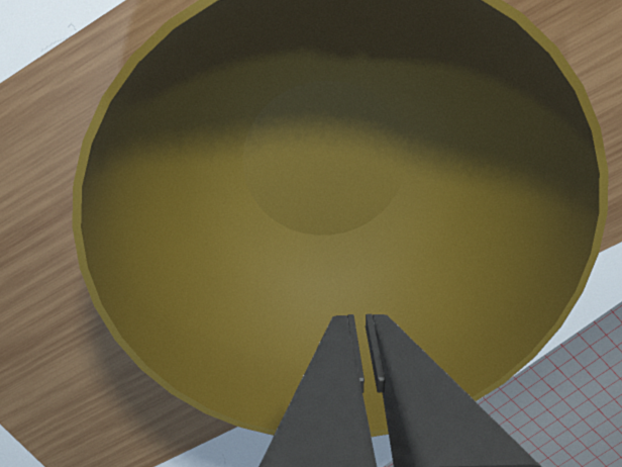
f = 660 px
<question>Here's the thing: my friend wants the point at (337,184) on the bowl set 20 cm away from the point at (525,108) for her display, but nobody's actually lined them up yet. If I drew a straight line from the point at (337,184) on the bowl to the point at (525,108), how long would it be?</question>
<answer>9.2 cm</answer>
